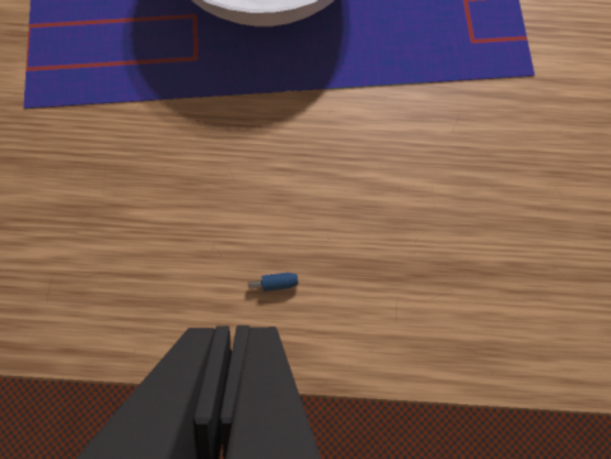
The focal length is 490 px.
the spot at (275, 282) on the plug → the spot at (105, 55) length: 10 inches
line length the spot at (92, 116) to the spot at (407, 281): 11 inches
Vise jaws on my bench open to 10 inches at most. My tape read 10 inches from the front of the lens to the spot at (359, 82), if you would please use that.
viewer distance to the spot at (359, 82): 10 inches
